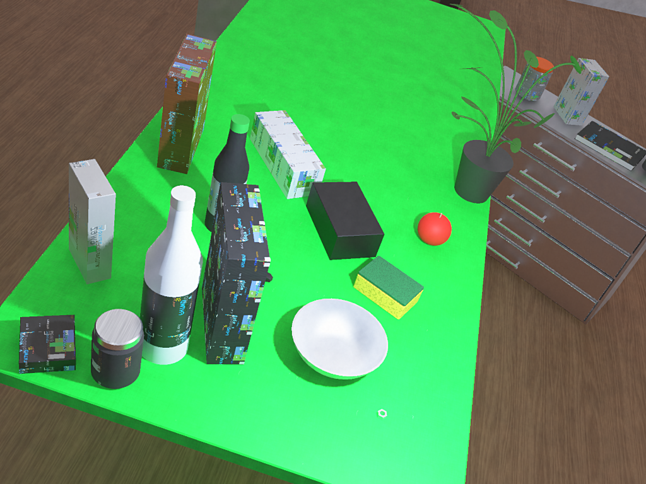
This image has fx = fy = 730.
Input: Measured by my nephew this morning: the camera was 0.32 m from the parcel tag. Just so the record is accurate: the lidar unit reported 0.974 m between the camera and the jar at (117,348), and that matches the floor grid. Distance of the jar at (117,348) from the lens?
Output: From what you told me, 0.974 m.
